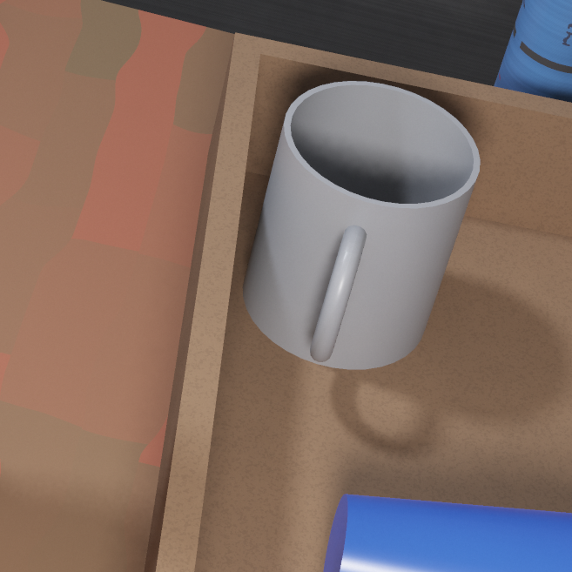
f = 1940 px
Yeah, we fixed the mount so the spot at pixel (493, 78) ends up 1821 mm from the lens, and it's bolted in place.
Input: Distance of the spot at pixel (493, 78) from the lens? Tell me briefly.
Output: The spot at pixel (493, 78) is at a depth of 1821 mm.
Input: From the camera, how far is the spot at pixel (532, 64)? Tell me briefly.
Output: The range from the camera to the spot at pixel (532, 64) is 1267 mm.
